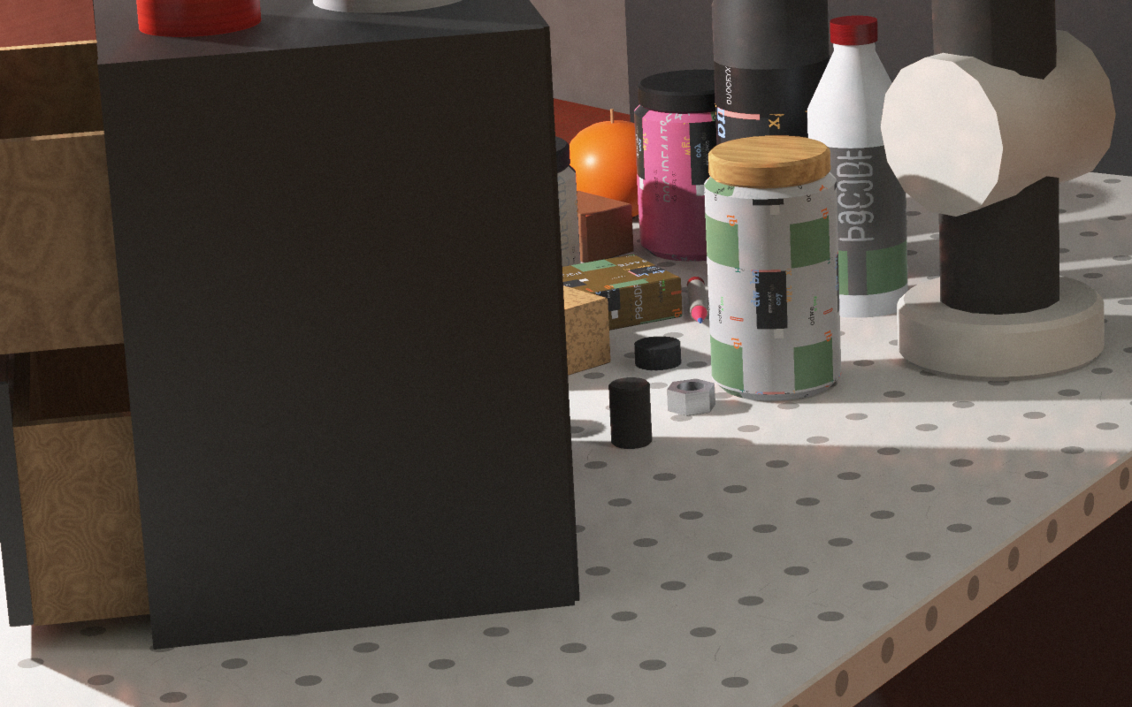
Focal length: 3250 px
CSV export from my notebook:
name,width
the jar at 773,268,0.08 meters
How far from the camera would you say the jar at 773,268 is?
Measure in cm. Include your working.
Physical size = 8.0 cm, as given
Endpoints: (707, 270), (837, 266)
Apparent size = √((837 − 707)² + (270 − 266)²) = 130 px
Depth = focal length × physical size / apparent size = 3250 × 8.0 / 130 = 200.0 cm
